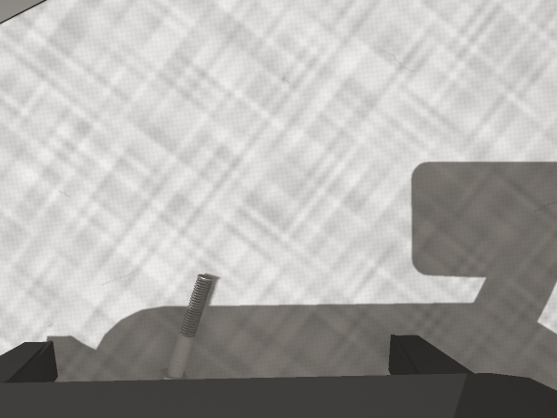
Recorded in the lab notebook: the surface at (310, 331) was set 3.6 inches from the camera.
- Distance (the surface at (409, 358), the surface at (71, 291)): 2.6 inches
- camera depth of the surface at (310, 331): 3.6 inches
